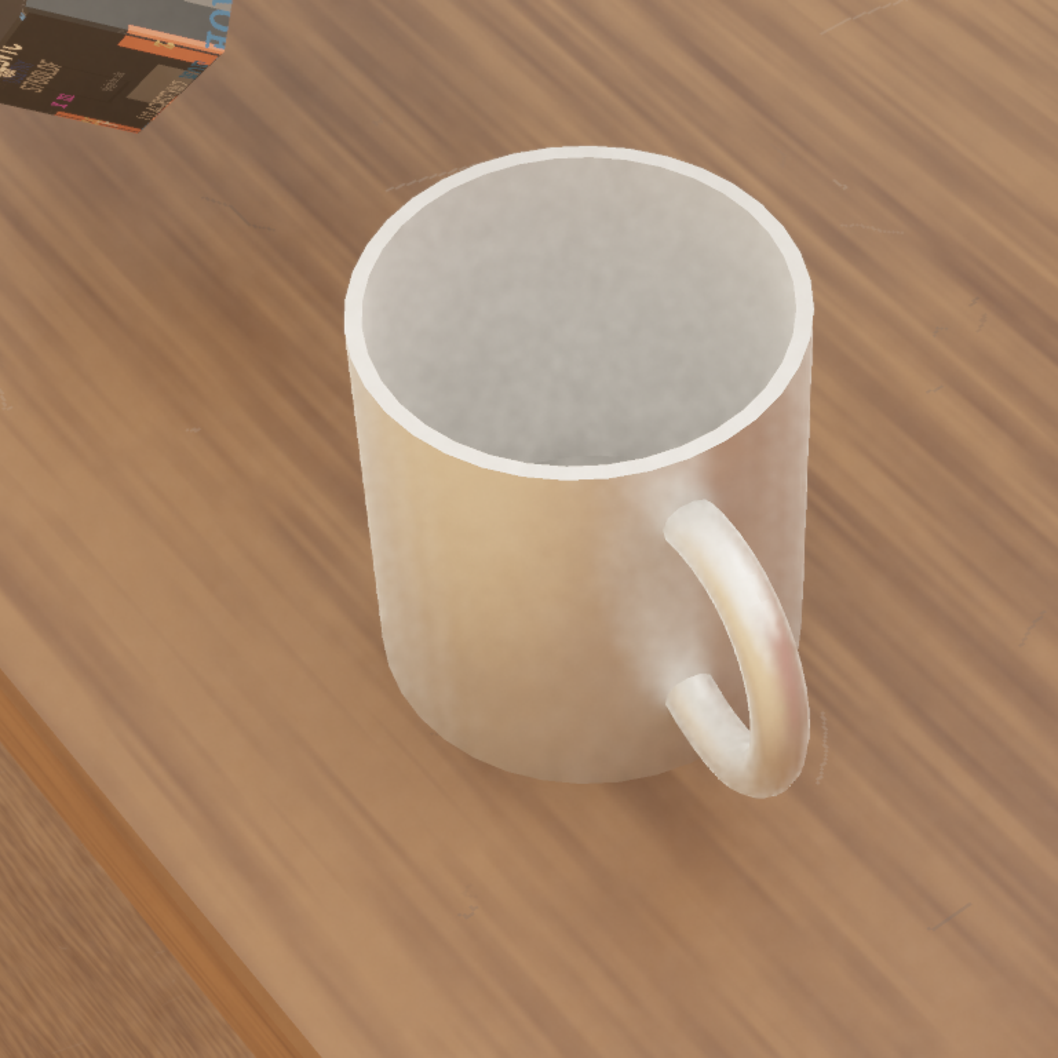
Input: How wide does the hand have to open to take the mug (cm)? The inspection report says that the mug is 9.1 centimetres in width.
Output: 9.1 centimetres
